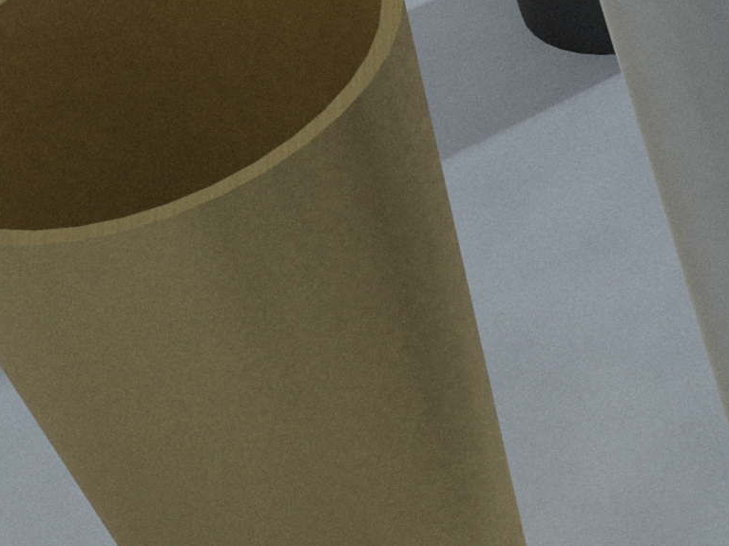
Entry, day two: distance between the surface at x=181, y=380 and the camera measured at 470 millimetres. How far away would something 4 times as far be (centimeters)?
188 cm
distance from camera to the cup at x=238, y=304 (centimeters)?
46.1 cm
